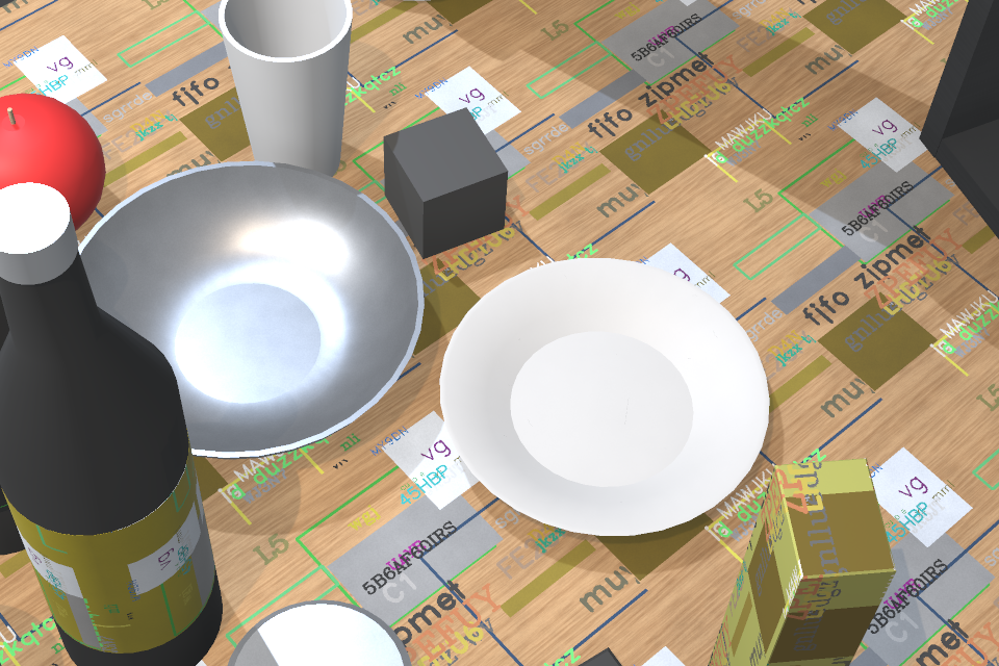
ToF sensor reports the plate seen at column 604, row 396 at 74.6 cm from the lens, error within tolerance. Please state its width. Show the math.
Distance ≈ 74.6 cm (your figure)
Edge pixels: (440, 396), (768, 396)
Size in the image = 768 - 440 = 328 px
Focal length ≈ 1740 px
True size = distance × size in the image / focal length = 74.6 × 328 / 1740 = 14.1 cm
